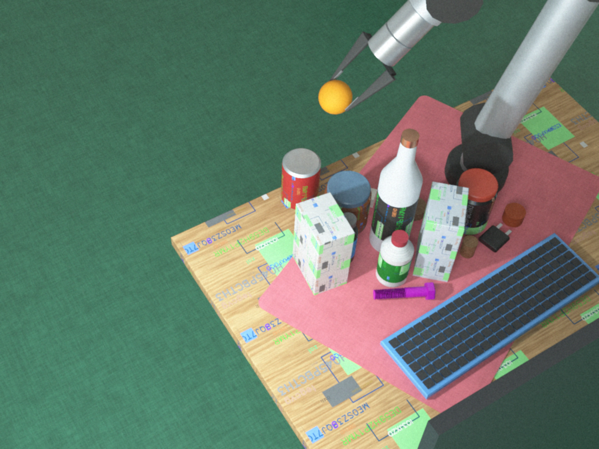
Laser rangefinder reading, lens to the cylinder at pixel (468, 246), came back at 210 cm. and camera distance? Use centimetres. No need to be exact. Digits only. 210
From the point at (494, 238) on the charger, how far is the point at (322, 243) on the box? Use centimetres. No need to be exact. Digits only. 49
